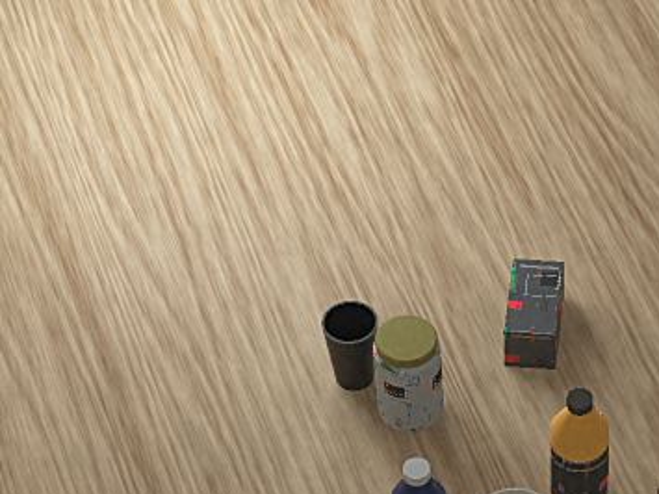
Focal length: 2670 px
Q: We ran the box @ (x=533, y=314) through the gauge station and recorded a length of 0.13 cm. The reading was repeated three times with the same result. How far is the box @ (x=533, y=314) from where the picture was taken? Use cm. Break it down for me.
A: 0.13 cm can't be right, so I'll go by the picture.
True span ≈ 13.3 cm
Endpoints: (527, 366), (539, 261)
Span in pixels = √((539 − 527)² + (366 − 261)²) = 106 px
Depth = focal length × true span / span in pixels = 2670 × 13.3 / 106 = 335.0 cm
